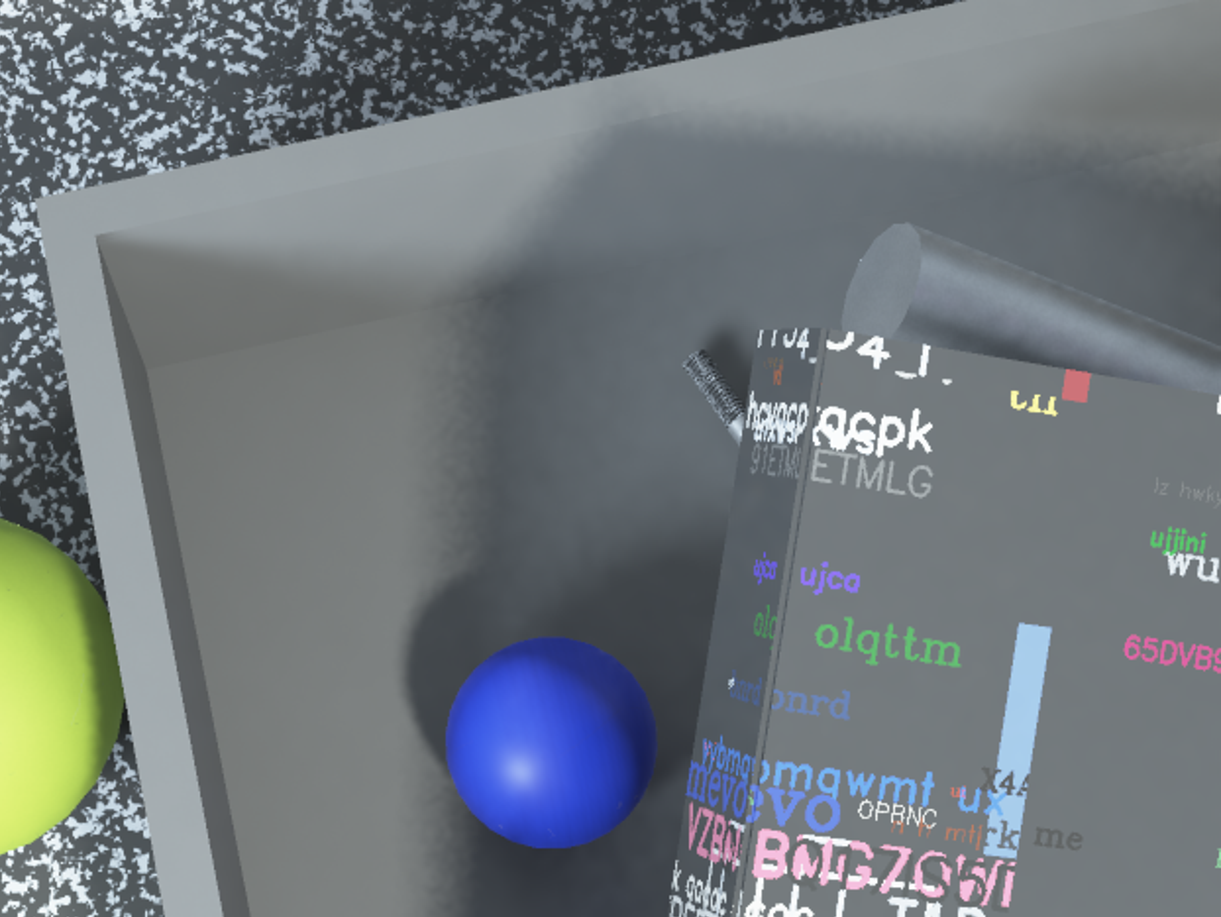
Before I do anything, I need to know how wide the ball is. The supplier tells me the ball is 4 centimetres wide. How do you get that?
Actual span = 4.0 cm (given)
There's nothing to calculate: the width is 4.0 cm.
